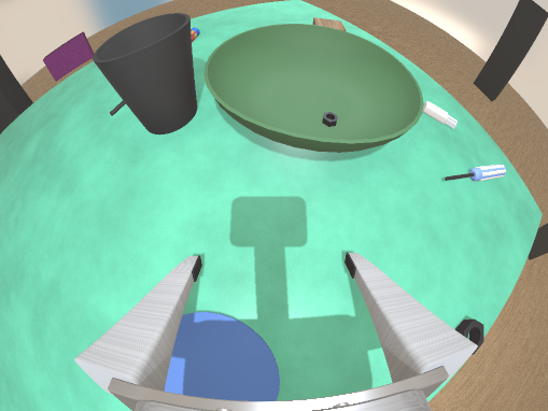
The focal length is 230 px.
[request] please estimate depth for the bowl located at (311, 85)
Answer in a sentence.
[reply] The camera sees the bowl located at (311, 85) at a depth of 23 cm.
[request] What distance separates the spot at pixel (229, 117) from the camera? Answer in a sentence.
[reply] The scene depth at the spot at pixel (229, 117) is 21.1 cm.
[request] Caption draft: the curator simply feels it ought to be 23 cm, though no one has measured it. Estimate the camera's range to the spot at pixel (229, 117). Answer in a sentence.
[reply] Measured from the camera, the spot at pixel (229, 117) is 21.1 cm away.
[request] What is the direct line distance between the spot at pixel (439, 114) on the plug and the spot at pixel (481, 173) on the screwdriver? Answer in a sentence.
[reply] The straight-line distance between the spot at pixel (439, 114) on the plug and the spot at pixel (481, 173) on the screwdriver is 8.7 cm.
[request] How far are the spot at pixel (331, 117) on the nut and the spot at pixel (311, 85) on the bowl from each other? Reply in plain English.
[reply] Straight-line distance, the spot at pixel (331, 117) on the nut to the spot at pixel (311, 85) on the bowl: 5.6 cm.
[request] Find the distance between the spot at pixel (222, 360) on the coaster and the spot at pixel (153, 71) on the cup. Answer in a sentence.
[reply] The Euclidean distance from the spot at pixel (222, 360) on the coaster to the spot at pixel (153, 71) on the cup measures 20.2 cm.
